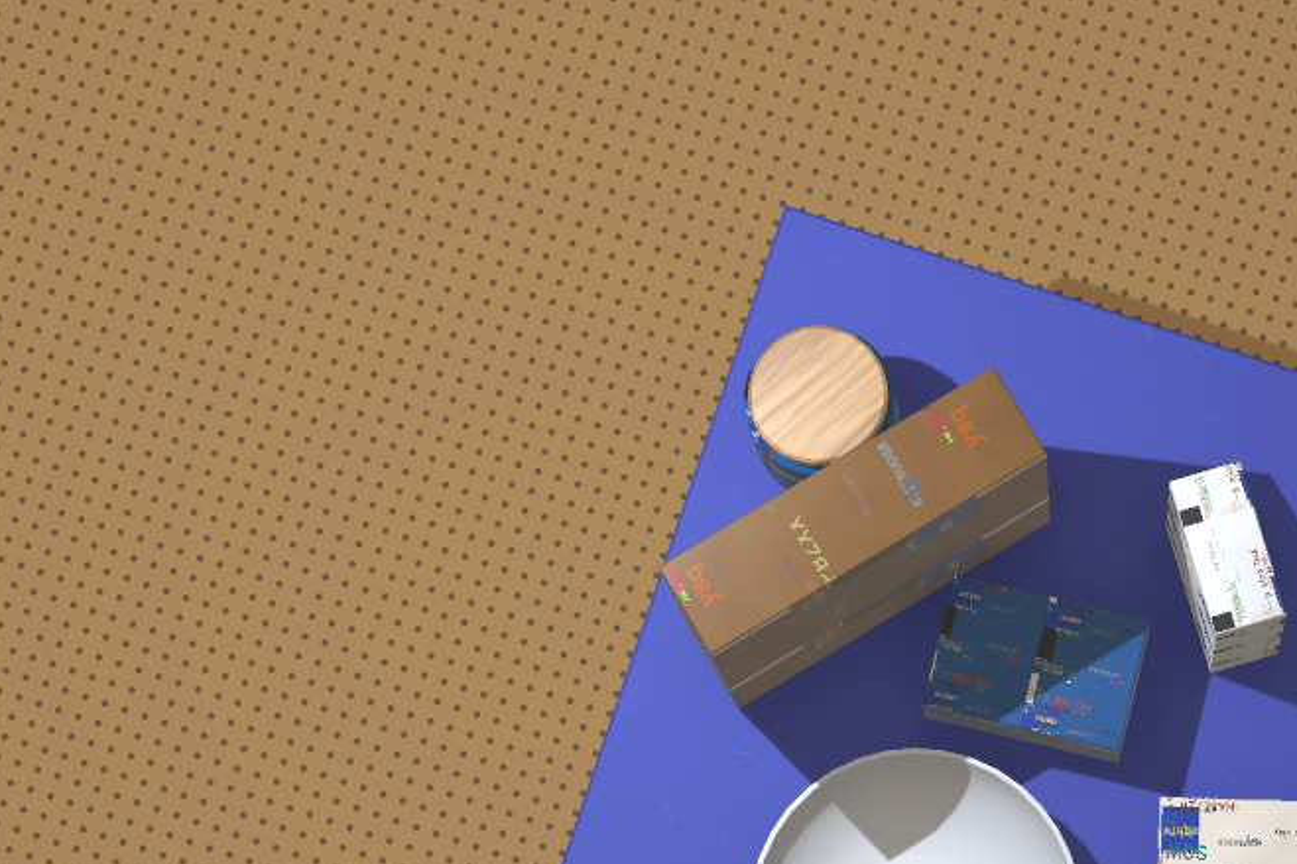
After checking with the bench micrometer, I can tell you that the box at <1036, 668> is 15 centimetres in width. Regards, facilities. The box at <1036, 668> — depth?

~478 centimetres

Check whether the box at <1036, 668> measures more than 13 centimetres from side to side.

yes

